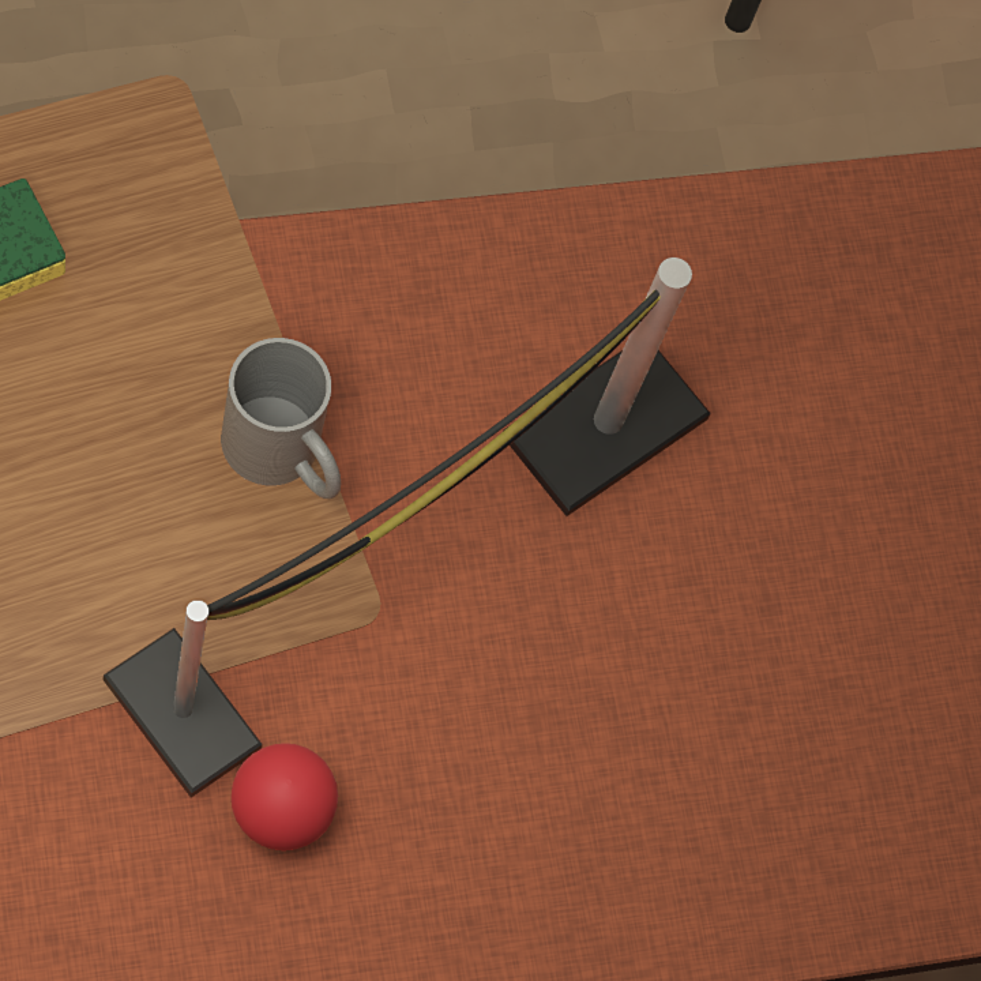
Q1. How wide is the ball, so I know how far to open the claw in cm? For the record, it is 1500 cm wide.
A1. That 1500 cm doesn't fit this picture. I'd estimate 7 cm.

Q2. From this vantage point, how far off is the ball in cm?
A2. 181 cm

